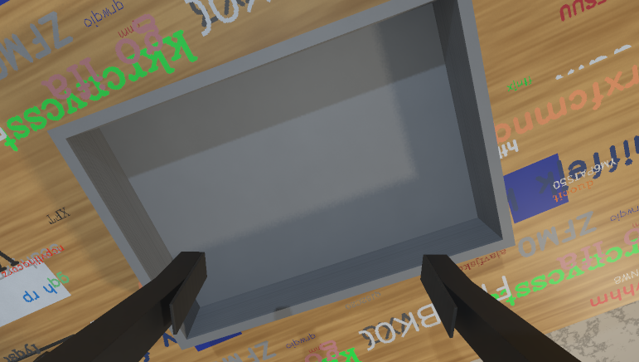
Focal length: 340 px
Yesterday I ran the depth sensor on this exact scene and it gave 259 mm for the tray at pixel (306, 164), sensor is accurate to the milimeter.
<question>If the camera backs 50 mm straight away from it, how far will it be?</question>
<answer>It works out to 309 mm.</answer>
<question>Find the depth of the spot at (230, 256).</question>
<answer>That's 282 mm.</answer>
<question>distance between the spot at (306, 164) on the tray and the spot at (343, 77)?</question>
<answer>It comes to 69 mm.</answer>
